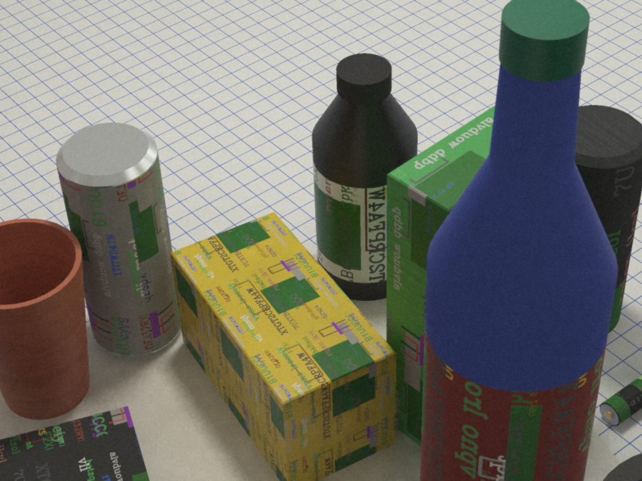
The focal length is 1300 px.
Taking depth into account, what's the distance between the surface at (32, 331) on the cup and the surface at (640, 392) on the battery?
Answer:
32.2 cm
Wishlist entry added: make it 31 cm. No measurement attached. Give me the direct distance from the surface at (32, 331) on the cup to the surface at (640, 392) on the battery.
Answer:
32.2 cm
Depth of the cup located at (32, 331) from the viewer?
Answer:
65.7 cm
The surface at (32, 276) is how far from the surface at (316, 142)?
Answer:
17.3 cm
